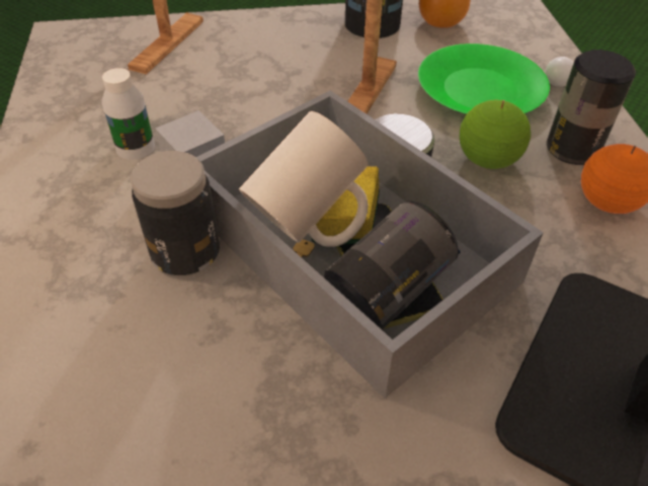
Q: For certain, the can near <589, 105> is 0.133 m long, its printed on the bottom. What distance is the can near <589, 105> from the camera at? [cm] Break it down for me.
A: Physical size = 13.3 cm (given)
Edges: (568, 163), (610, 52)
Size in the image = √((610 − 568)² + (163 − 52)²) = 119 px
Focal length ≈ 630 px
Depth = focal length × physical size ÷ size in the image = 630 × 13.3 ÷ 119 = 70.4 cm
